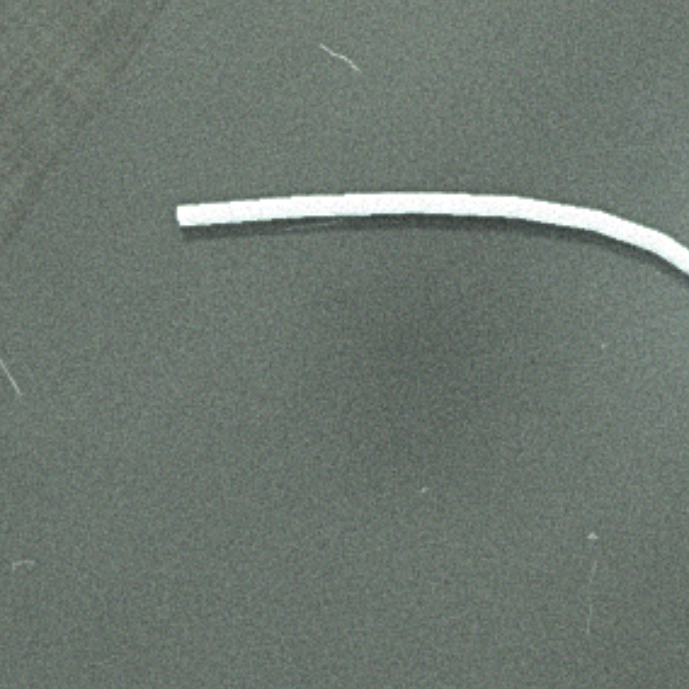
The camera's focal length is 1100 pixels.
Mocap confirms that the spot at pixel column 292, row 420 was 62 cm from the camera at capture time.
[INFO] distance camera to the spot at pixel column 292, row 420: 62 cm
